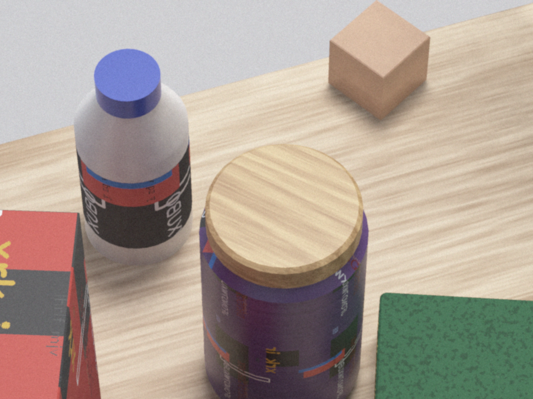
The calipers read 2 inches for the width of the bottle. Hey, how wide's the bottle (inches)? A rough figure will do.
2 inches
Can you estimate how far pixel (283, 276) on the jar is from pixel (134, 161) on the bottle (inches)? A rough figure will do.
about 5 inches
